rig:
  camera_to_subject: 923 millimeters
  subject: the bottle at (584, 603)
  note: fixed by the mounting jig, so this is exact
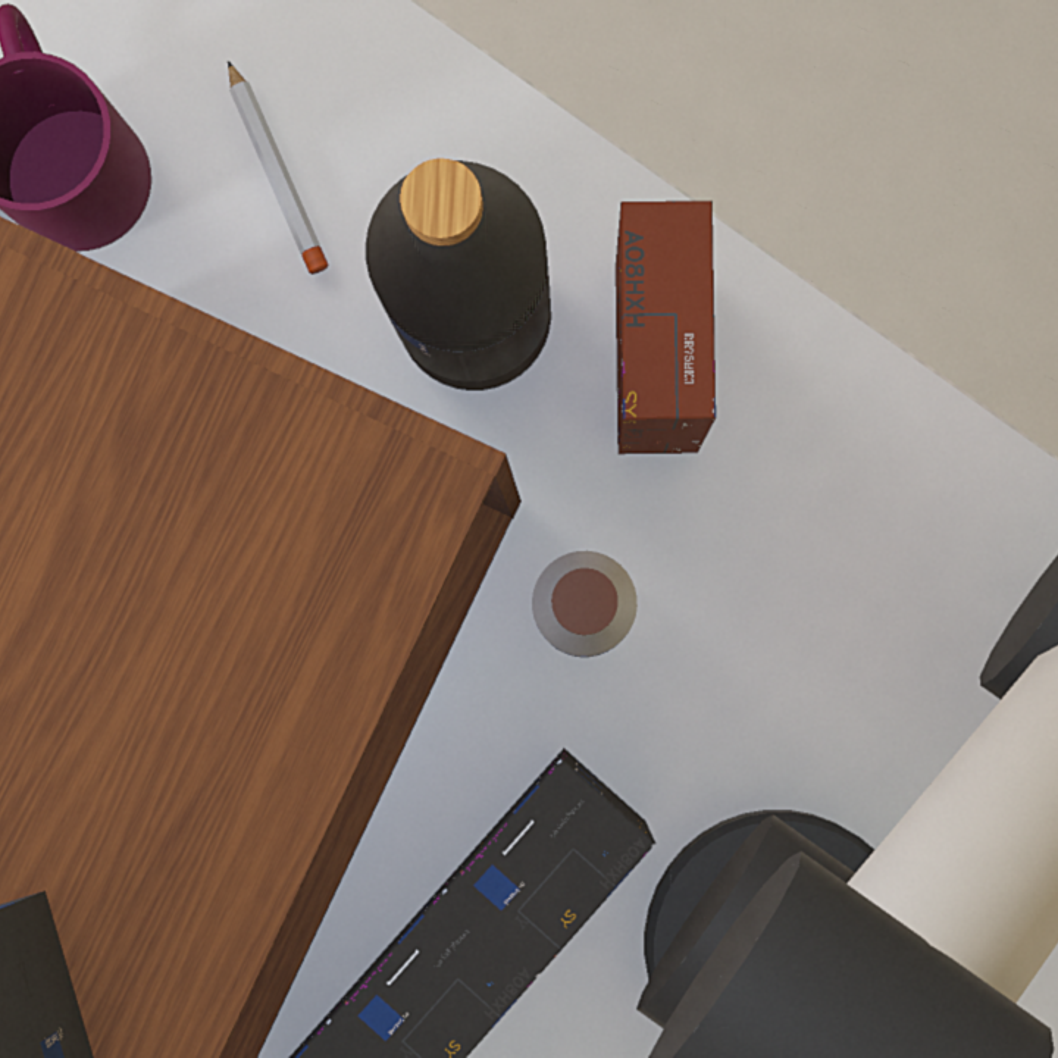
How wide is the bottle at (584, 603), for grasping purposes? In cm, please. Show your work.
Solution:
Depth = 92.3 cm (as stated)
Edges: (532, 603), (637, 603)
Apparent size = 637 - 532 = 105 px
Focal length: about 2530 px
Physical size = depth * apparent size / focal length = 92.3 * 105 / 2530 = 3.8 cm
